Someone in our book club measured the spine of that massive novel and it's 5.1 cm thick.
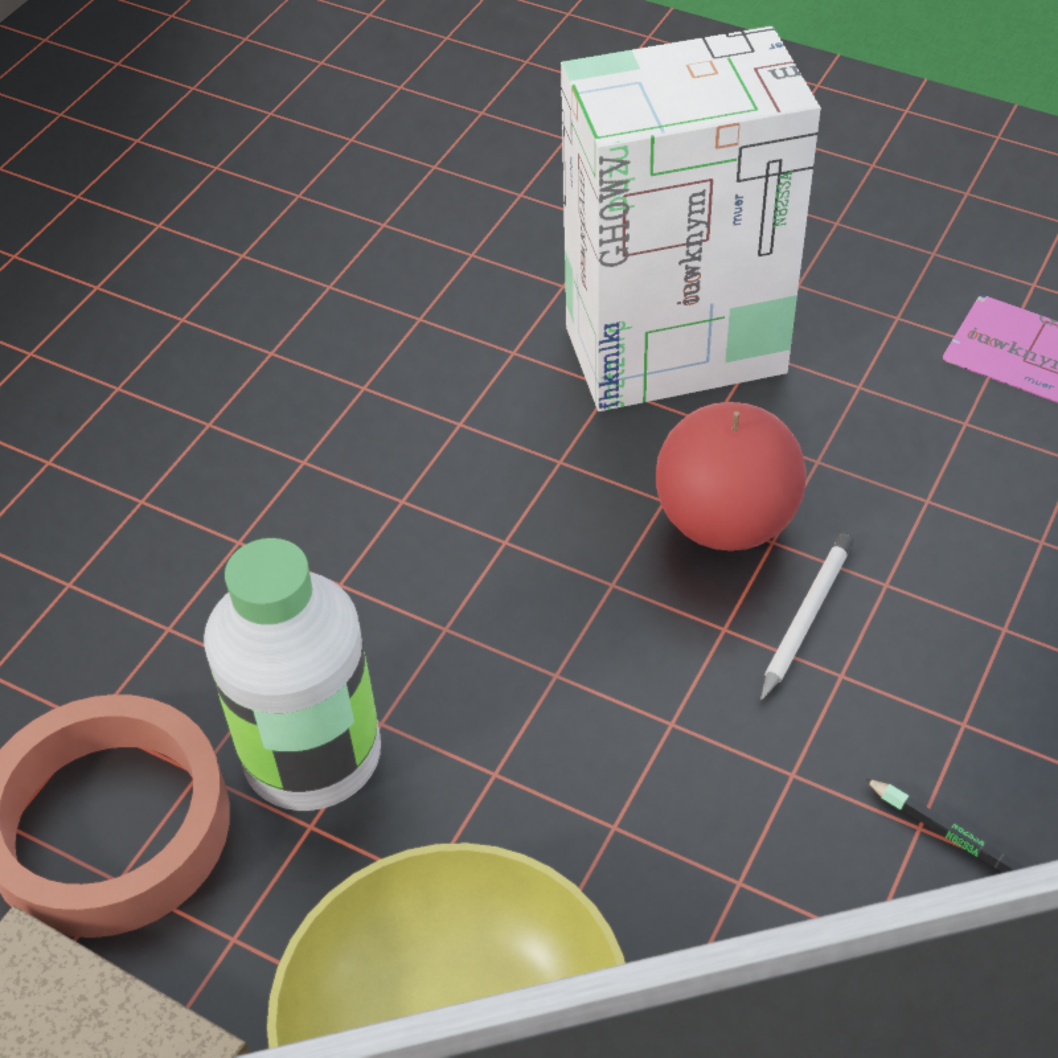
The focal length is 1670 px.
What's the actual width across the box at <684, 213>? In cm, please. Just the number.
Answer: 11.1
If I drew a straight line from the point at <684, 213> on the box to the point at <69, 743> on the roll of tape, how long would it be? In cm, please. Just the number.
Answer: 34.7
